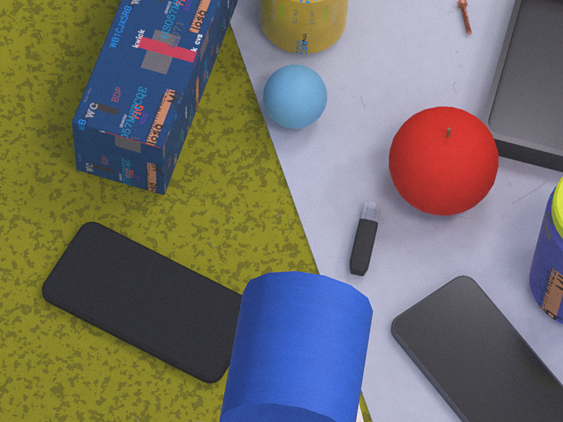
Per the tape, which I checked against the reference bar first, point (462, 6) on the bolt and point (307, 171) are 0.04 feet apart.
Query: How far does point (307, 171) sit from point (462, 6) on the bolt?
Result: It looks closer to 0.6 feet, so I'd double-check that 0.04 feet.
